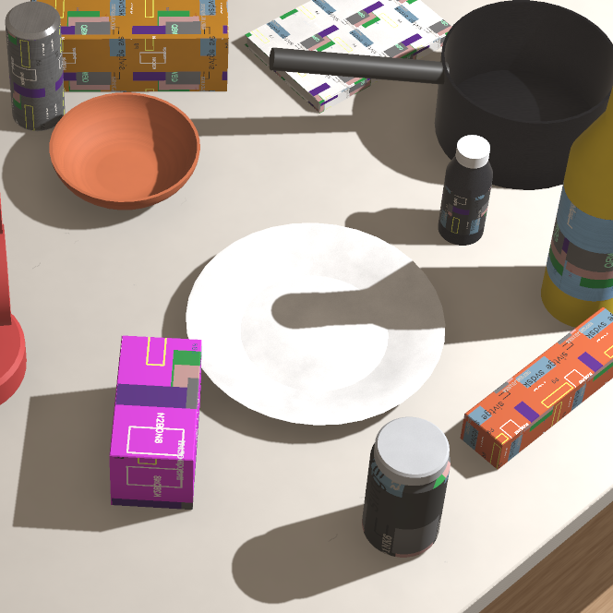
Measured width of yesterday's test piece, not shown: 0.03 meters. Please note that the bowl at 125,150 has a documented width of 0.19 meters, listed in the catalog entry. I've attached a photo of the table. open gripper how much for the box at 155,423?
0.1 meters
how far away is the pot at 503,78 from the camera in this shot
2.8 meters
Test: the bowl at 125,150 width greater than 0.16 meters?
yes
